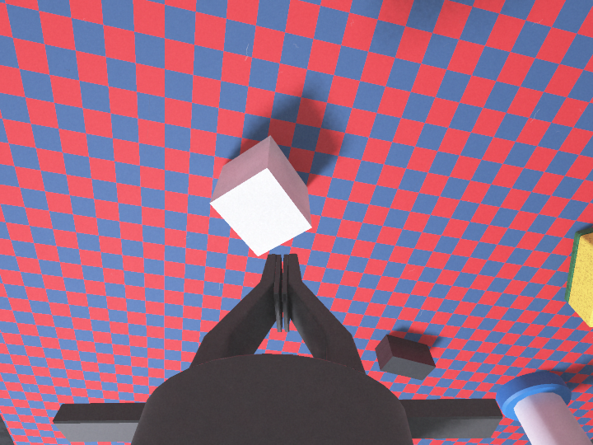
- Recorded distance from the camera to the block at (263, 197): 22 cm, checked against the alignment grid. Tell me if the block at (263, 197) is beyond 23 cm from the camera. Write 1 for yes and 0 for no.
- 0
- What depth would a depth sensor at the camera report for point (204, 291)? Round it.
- roughly 34 cm
